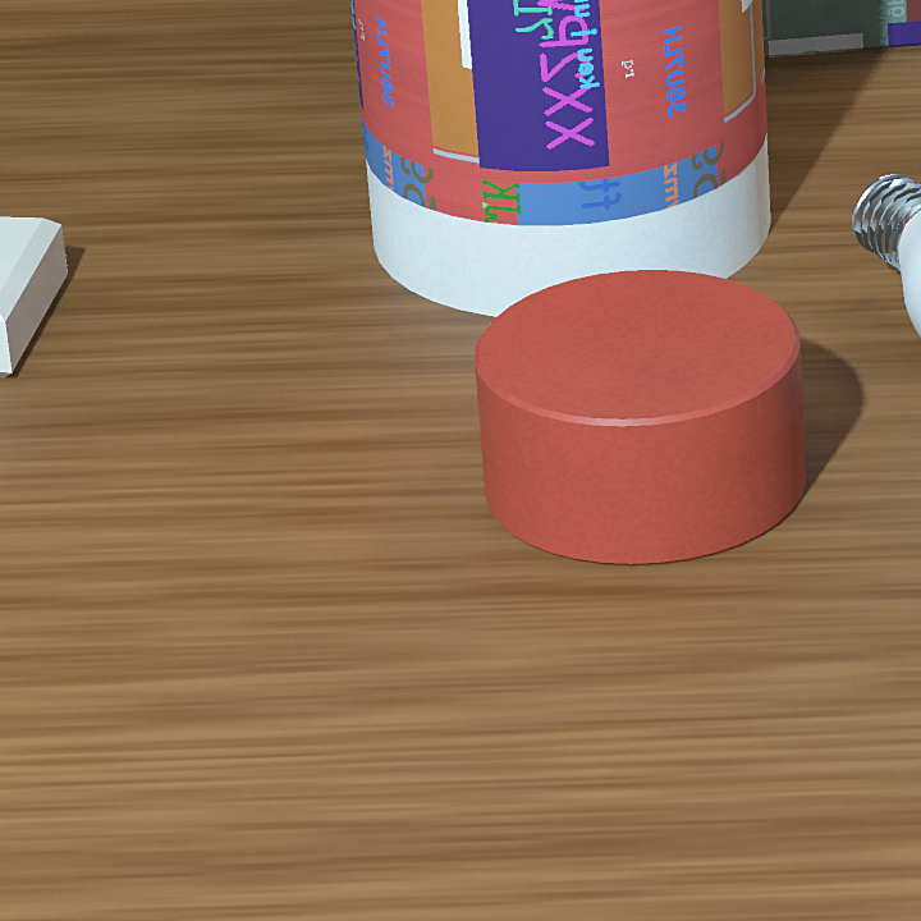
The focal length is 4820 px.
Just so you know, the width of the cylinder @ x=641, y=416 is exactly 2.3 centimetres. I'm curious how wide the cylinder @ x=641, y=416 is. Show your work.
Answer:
Real size ≈ 2.3 cm (as stated)
There's nothing to calculate: the width is 2.3 cm.
